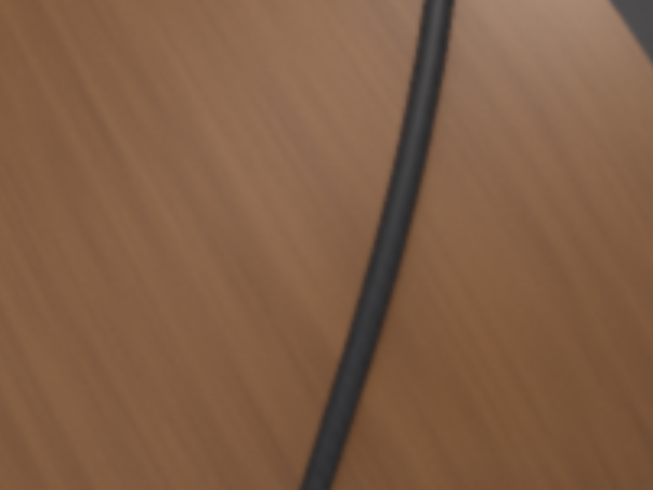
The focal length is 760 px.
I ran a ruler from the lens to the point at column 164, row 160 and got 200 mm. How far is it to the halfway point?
100 mm
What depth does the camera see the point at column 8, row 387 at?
211 mm
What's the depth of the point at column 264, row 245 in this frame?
195 mm
